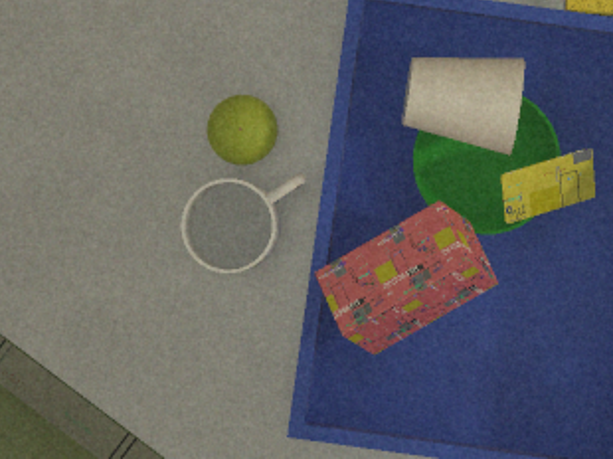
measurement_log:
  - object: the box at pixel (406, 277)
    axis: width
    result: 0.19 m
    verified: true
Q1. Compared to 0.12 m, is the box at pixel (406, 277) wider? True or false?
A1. True.

